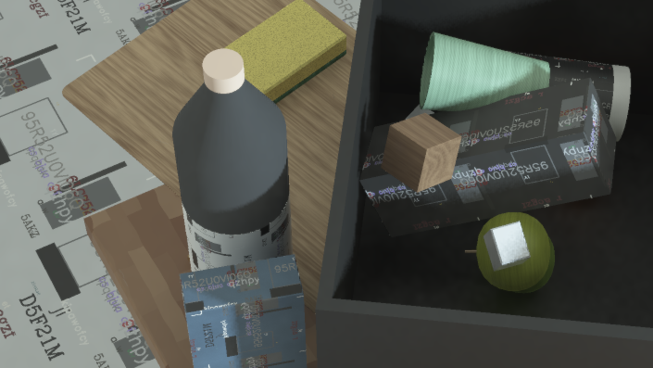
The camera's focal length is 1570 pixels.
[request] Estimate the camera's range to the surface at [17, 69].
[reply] 2.642 metres
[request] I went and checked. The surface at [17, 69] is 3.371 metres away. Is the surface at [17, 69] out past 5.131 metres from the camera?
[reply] No
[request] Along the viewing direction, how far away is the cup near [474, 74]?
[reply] 1.68 metres
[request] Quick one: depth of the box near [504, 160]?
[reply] 1.634 metres
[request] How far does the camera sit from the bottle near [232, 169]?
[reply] 1.517 metres
